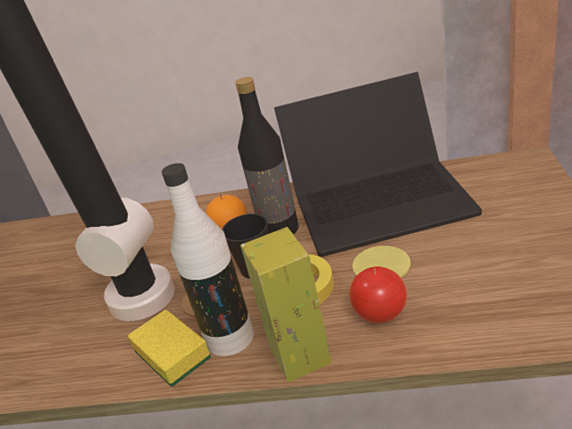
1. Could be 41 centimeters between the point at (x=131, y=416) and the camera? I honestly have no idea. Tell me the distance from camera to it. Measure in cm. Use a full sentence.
The z-distance from the camera to the point at (x=131, y=416) is 175 centimeters.
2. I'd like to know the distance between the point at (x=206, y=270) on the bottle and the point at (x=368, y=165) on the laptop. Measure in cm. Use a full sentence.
A string stretched from the point at (x=206, y=270) on the bottle to the point at (x=368, y=165) on the laptop would measure 52 centimeters.
